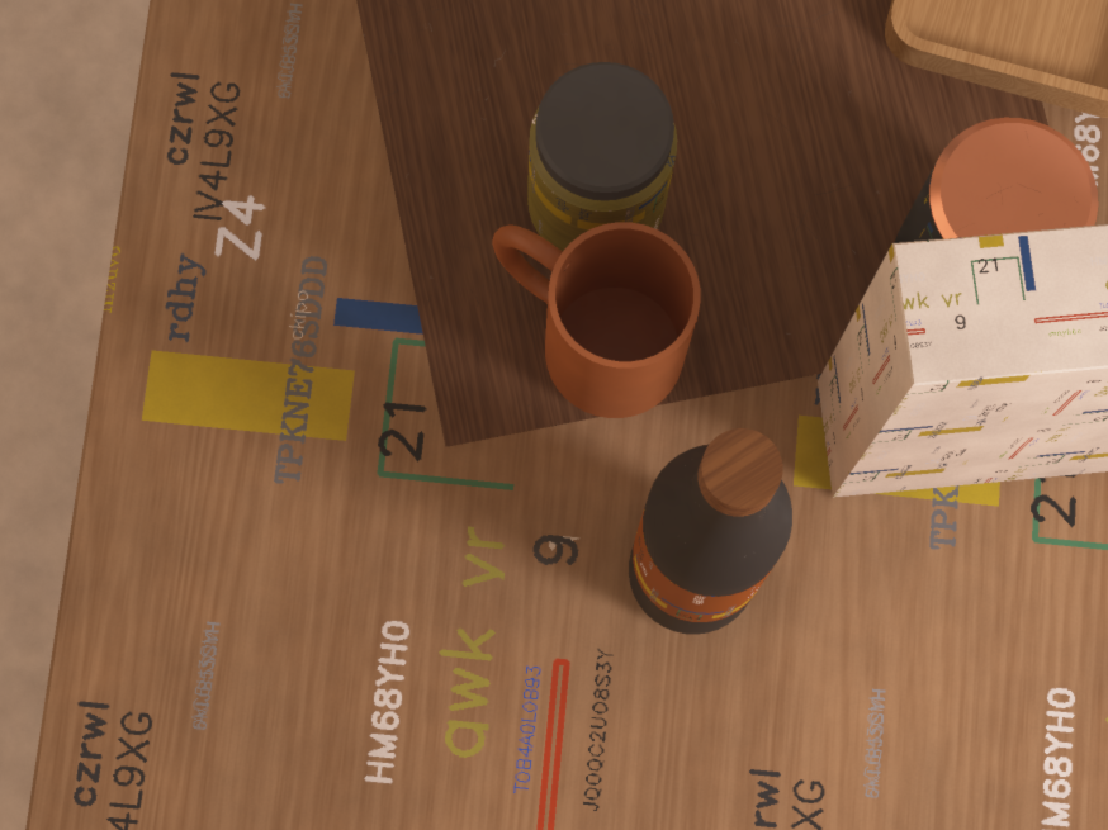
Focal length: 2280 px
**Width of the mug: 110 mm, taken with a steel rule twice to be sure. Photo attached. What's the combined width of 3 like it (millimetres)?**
330 mm

